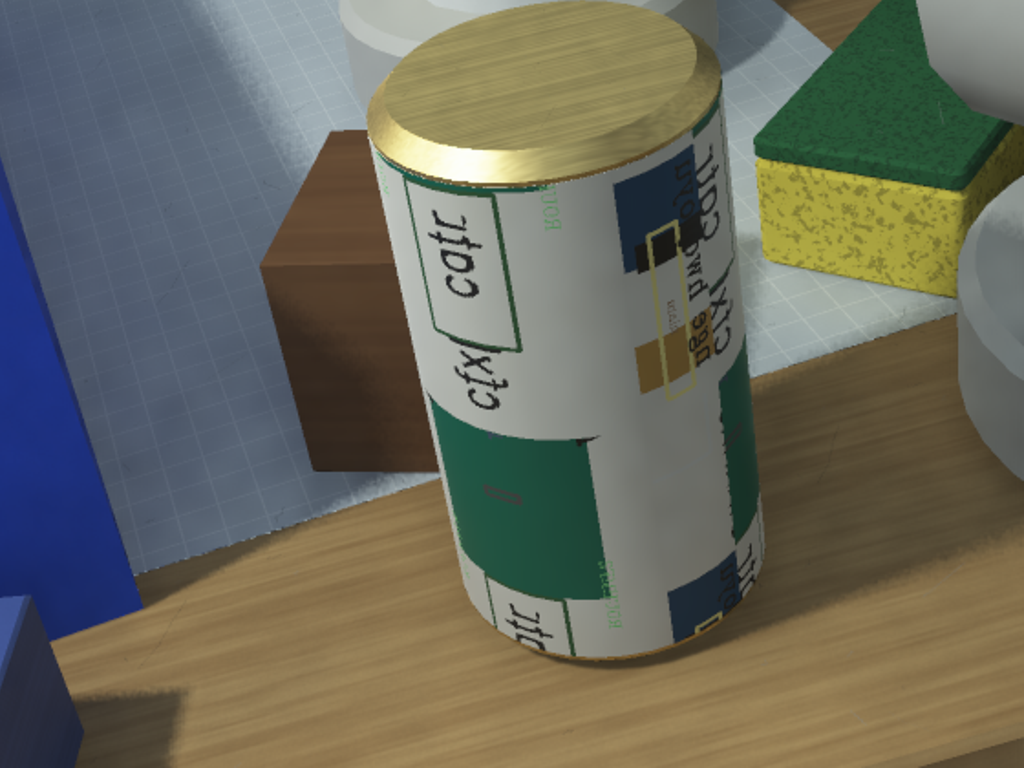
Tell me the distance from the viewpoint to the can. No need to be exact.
approx. 13 inches
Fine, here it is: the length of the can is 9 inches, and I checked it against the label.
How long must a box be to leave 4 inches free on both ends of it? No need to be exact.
17 inches
